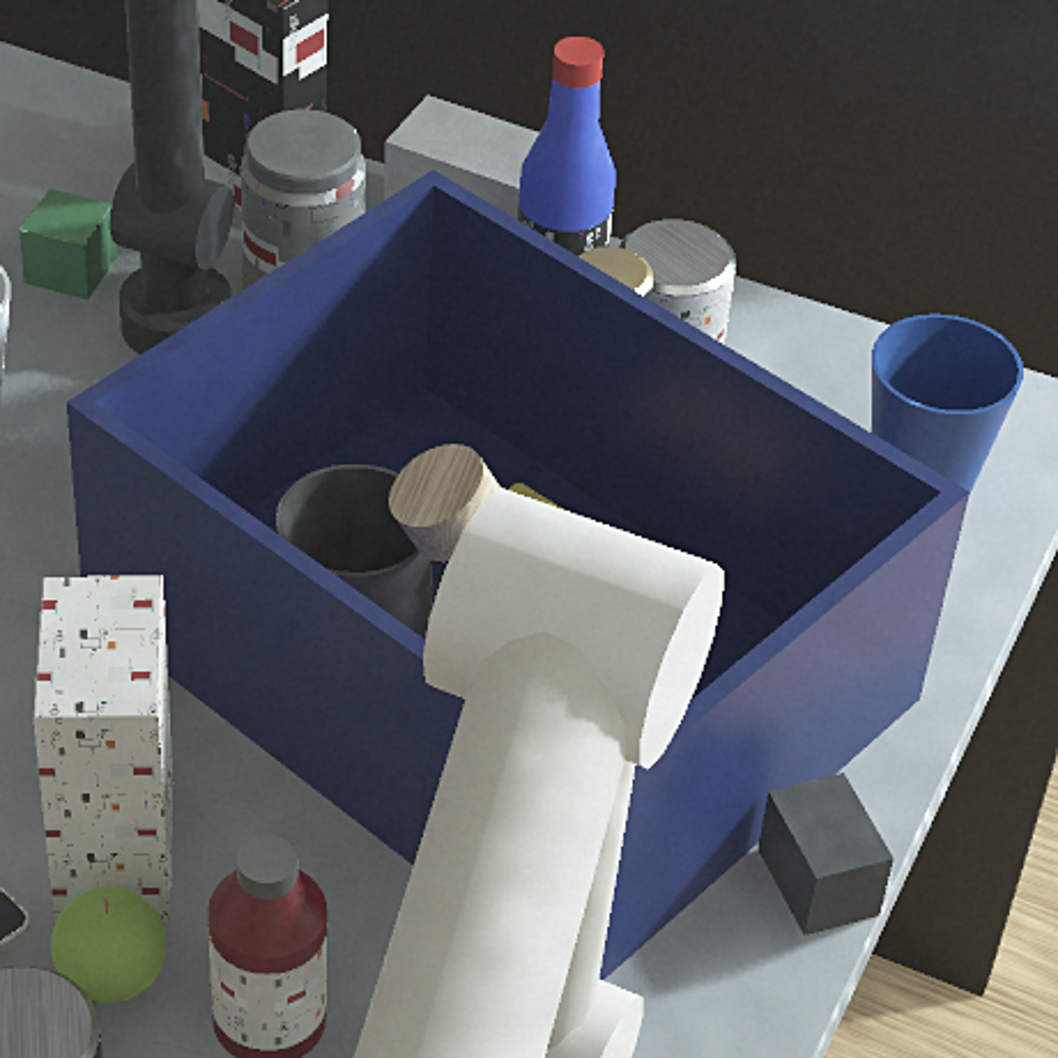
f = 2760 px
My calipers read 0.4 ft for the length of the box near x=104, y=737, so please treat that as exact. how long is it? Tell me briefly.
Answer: 0.4 ft end to end.
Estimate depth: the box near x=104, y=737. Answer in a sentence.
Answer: That's 3.3 ft.
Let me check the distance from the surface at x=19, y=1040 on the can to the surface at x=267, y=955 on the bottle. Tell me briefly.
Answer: 0.3 ft
